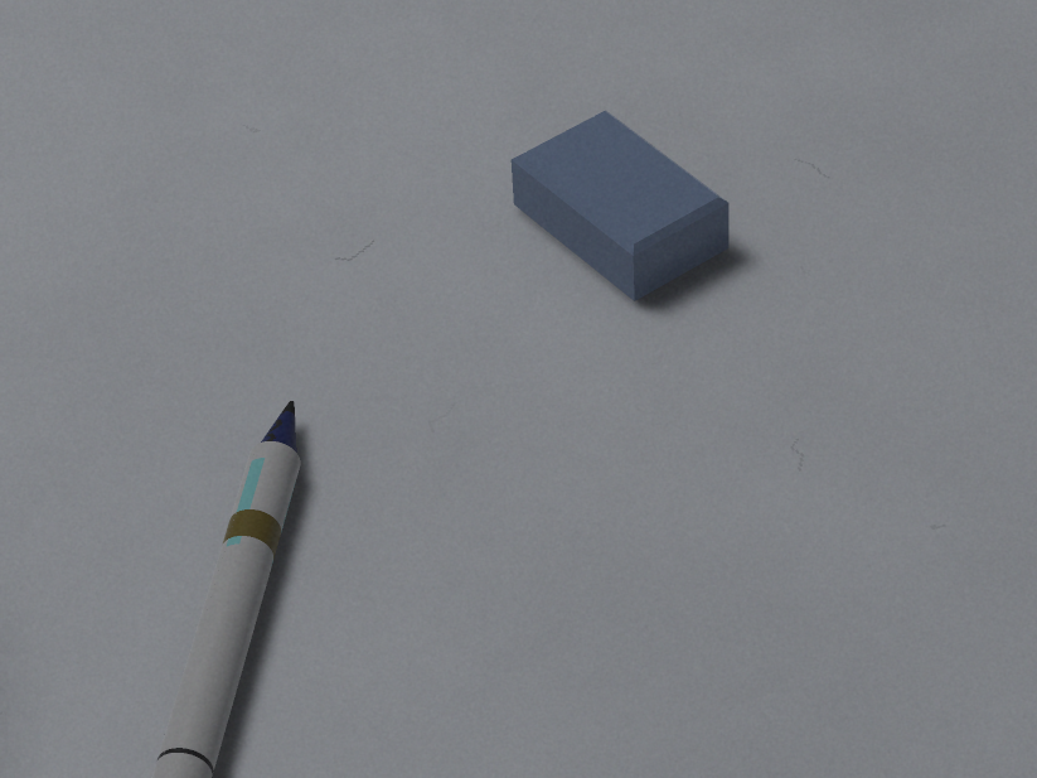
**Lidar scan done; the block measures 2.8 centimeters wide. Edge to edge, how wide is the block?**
2.8 centimeters

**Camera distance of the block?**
63.9 centimeters

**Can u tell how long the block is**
4.2 centimeters

